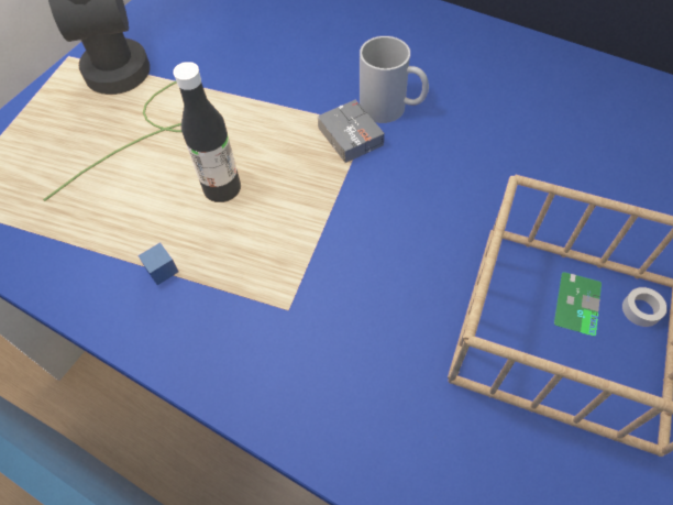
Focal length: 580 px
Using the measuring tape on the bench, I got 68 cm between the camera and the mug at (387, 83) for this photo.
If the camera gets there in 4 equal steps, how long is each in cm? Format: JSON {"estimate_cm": 17}
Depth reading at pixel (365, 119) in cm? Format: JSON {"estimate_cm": 70.8}
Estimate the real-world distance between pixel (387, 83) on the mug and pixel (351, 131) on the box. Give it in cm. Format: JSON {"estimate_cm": 7}
